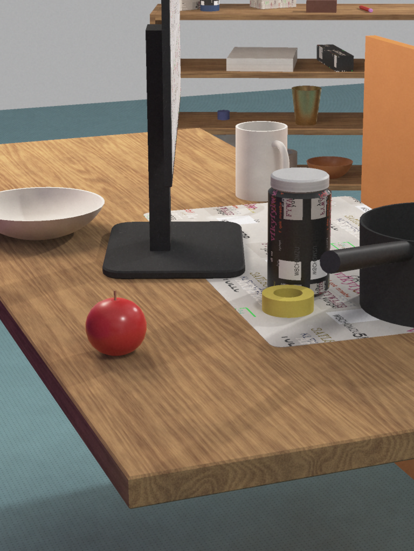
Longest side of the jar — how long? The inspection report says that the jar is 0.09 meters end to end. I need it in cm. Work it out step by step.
Real size ≈ 9.0 cm (as stated)
No estimate is needed, so the answer is 9.0 cm.
